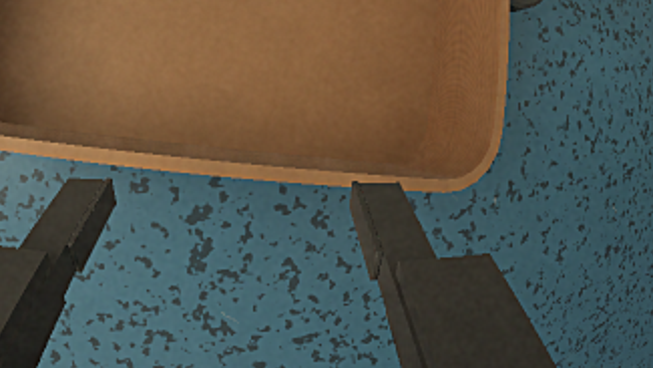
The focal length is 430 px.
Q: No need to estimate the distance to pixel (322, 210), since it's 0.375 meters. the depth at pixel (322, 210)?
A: It's 0.375 meters away.
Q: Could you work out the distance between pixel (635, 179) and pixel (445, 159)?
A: It comes to 0.406 meters.
